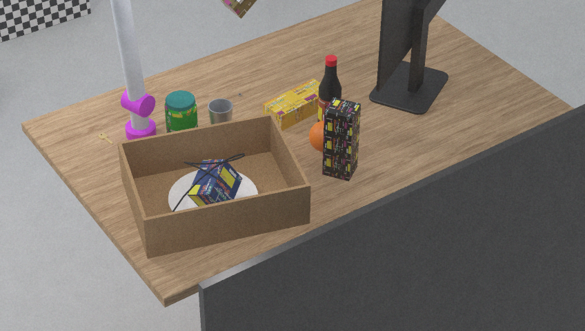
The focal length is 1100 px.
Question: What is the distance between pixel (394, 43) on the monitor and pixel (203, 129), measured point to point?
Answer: 0.54 metres

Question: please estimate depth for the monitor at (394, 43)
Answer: 2.84 metres

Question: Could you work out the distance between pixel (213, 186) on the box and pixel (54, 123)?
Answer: 0.61 metres

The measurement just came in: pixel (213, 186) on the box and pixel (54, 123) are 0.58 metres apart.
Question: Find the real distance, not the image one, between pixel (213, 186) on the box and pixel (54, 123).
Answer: 0.58 metres

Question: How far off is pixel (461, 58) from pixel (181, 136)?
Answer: 0.9 metres

